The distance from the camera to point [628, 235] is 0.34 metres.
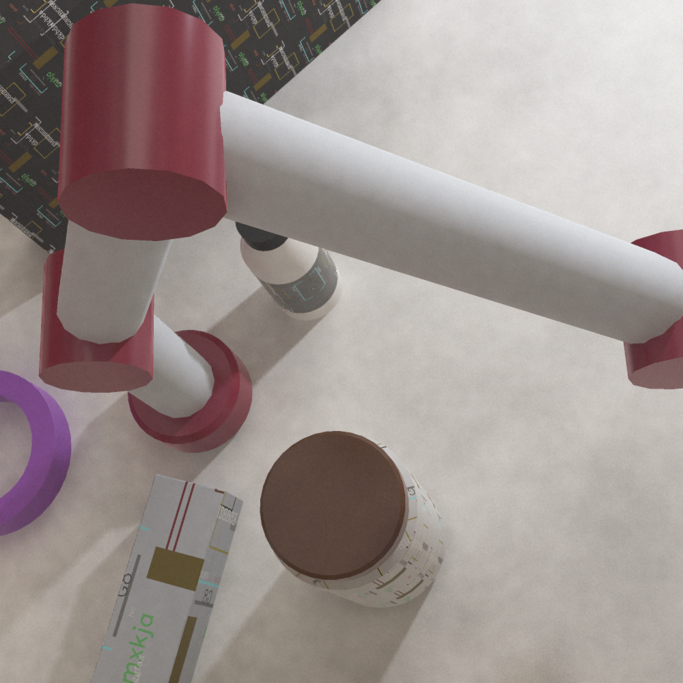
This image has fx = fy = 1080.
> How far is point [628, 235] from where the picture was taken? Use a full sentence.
The depth of point [628, 235] is 0.34 metres.
